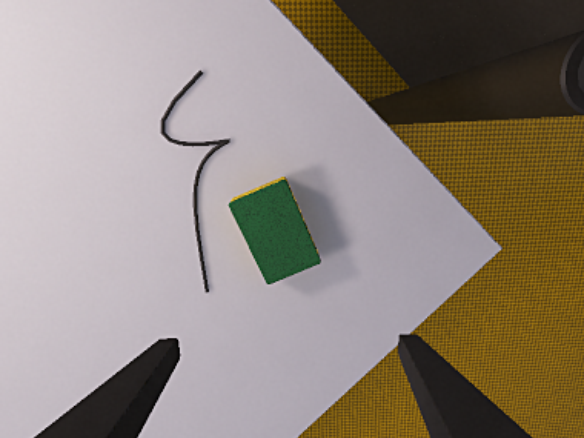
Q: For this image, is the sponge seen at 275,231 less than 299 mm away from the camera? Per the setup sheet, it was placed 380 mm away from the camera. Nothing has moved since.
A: nope
